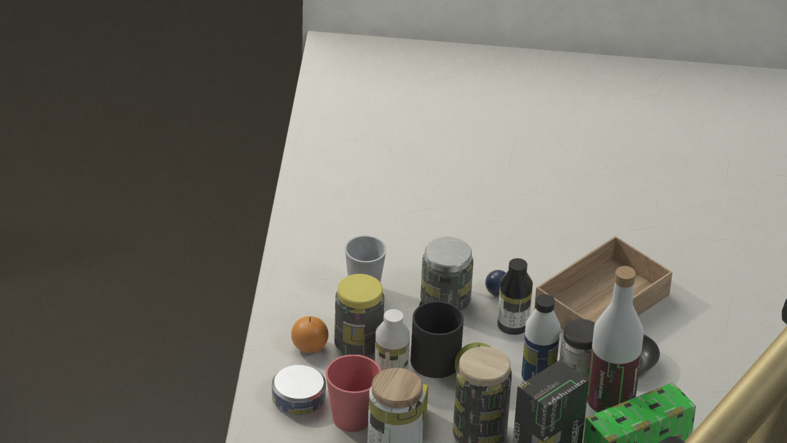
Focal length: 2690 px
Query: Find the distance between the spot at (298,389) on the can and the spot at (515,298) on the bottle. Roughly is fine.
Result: 39 centimetres.
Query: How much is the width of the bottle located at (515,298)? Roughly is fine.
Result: 5 centimetres.
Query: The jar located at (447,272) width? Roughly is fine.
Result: 8 centimetres.
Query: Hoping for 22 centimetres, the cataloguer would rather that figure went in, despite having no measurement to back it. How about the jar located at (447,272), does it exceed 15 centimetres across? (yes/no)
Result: No.
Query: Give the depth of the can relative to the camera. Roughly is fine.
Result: 420 centimetres.
